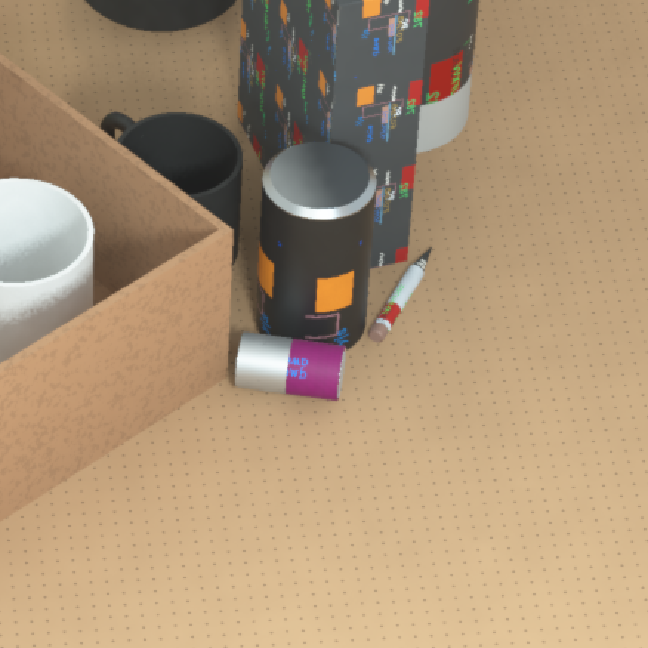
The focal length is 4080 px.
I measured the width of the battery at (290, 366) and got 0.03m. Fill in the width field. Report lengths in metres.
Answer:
0.03m
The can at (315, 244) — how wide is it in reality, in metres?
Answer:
0.06m
